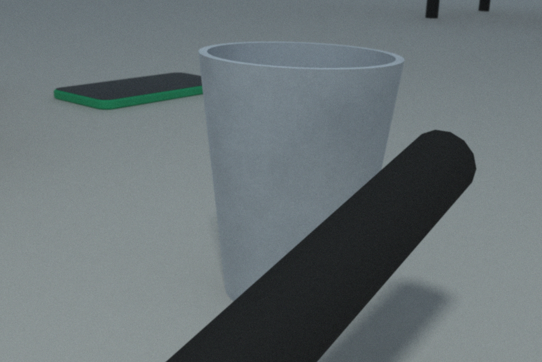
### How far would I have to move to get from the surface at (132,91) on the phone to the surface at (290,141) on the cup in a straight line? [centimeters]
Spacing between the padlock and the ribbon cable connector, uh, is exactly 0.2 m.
42.2 cm

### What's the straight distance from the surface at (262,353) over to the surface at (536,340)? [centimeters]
15.1 cm

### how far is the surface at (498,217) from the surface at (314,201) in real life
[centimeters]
16.8 cm

